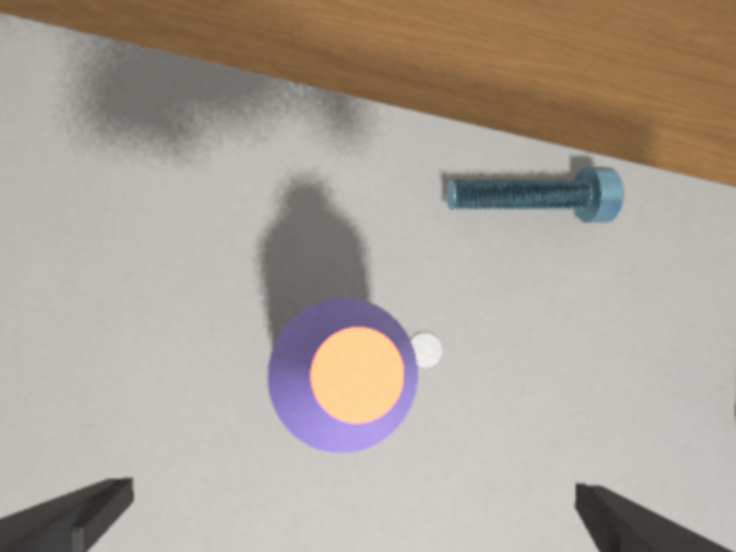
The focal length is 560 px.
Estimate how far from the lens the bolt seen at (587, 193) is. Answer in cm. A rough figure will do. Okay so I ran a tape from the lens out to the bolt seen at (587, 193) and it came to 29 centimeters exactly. 29 centimeters
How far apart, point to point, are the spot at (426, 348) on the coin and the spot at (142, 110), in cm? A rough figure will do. approximately 19 centimeters
